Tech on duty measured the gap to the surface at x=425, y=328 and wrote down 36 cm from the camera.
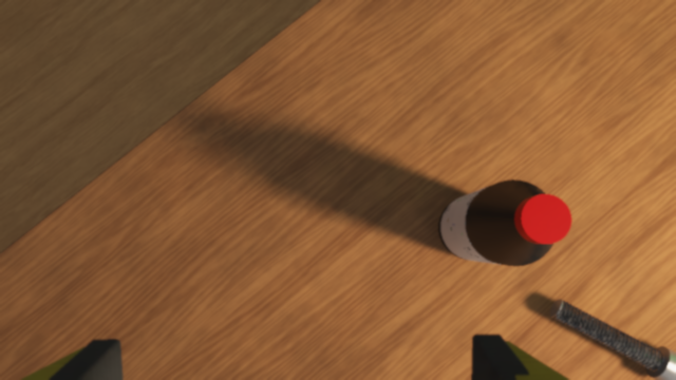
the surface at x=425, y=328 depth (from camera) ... 36 cm
